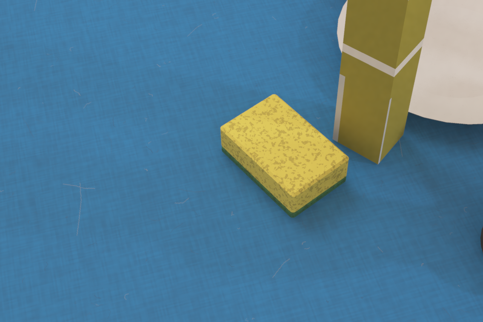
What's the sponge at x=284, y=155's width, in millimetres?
roughly 63 mm
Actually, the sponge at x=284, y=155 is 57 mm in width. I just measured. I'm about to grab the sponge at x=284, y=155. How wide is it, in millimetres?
57 mm
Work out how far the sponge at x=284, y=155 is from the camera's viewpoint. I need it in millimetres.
roughly 564 mm
